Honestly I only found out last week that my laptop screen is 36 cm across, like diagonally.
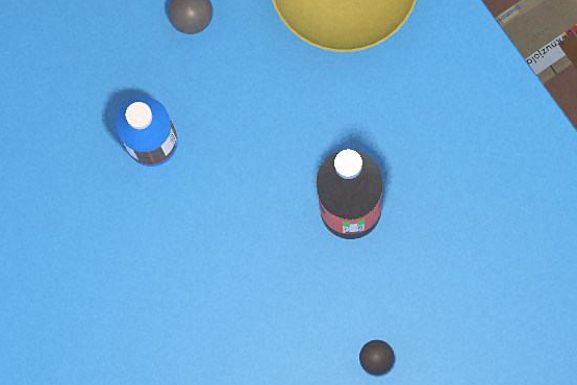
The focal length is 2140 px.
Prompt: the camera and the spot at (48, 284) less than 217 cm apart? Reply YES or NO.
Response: NO

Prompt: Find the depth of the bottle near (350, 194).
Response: roughly 242 cm

